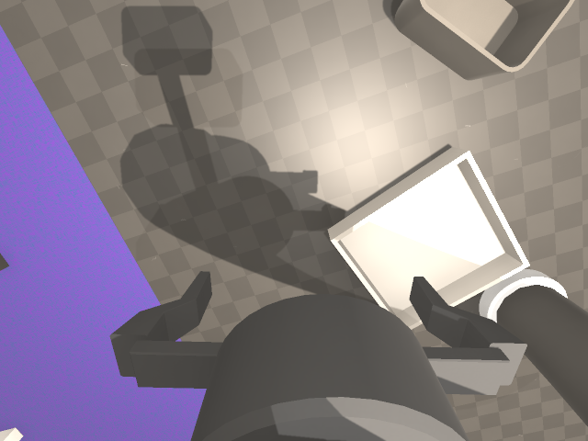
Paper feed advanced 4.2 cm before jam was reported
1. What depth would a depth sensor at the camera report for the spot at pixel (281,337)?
7.1 cm
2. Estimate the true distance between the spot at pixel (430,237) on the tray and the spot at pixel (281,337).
30.3 cm
